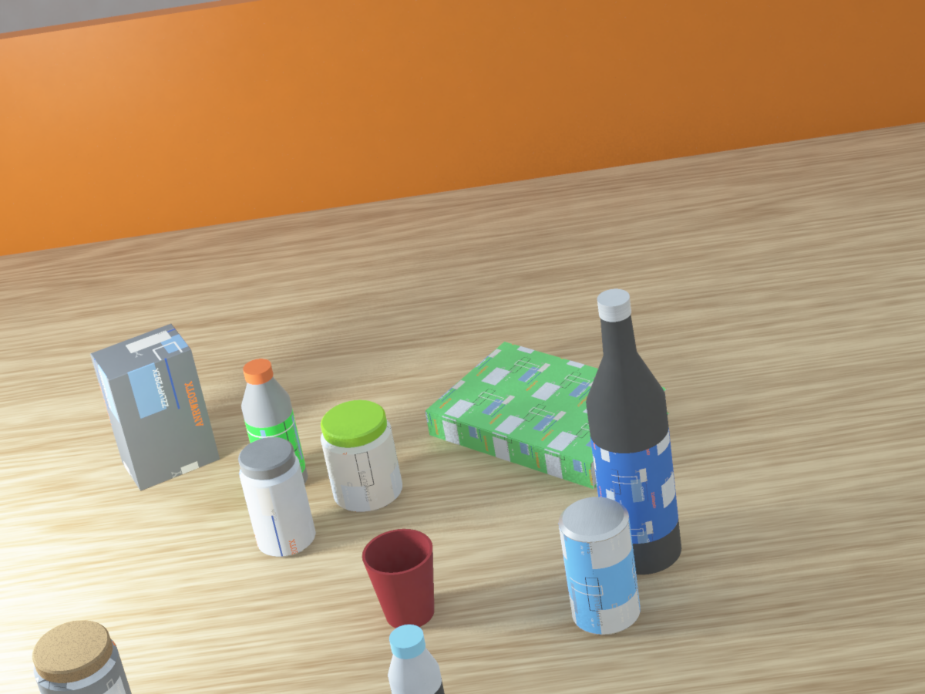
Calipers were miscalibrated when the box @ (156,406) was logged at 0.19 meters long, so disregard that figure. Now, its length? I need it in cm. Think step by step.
Depth ≈ 219.0 cm
Edges: (136, 336), (177, 476)
Size in pixels = sqrt((177 - 136)^2 + (476 - 336)^2) = 146 px
Focal length ≈ 1980 px
True size = depth * size in pixels / focal length = 219.0 * 146 / 1980 = 16.1 cm
